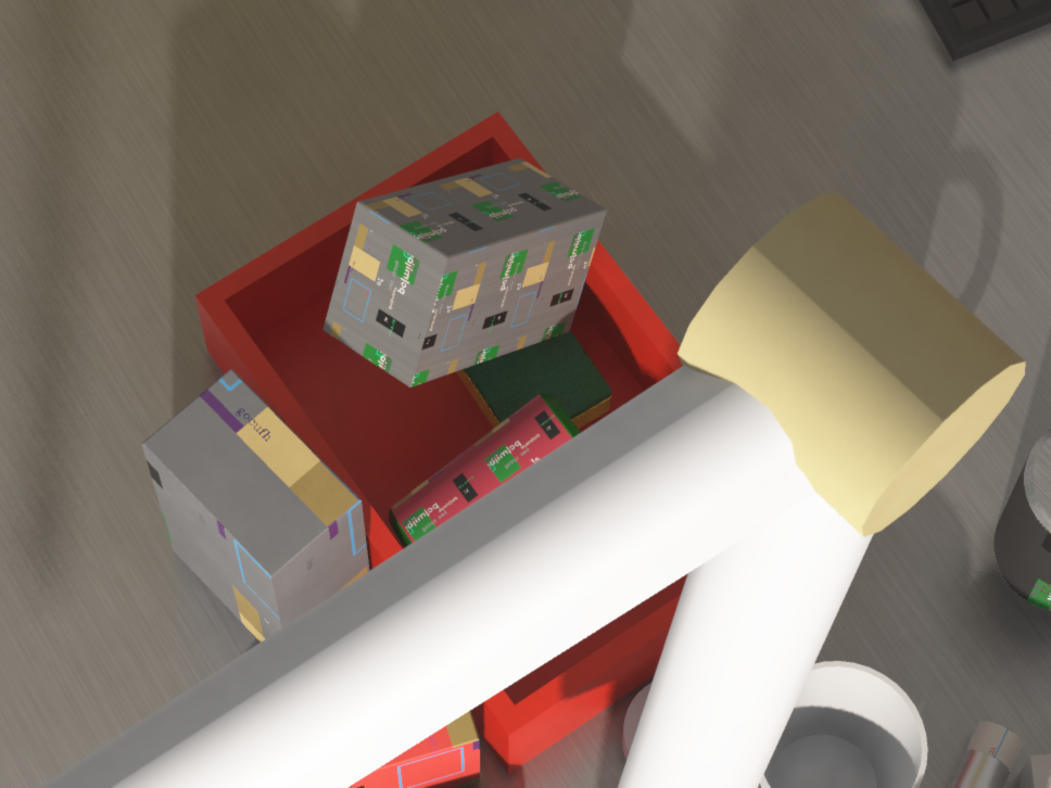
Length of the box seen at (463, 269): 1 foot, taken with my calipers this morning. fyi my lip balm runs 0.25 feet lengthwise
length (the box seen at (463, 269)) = 1 foot.
